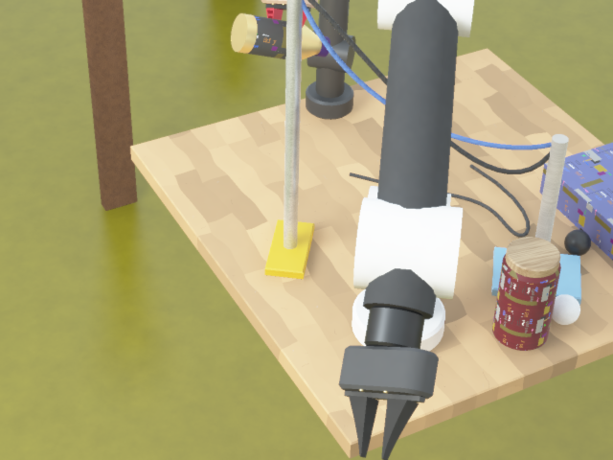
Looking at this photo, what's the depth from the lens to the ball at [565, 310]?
Approximately 6 feet
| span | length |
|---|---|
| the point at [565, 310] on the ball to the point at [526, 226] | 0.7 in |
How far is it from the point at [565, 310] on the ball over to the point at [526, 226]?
That 0.7 in doesn't fit this picture. I'd estimate 0.7 feet.
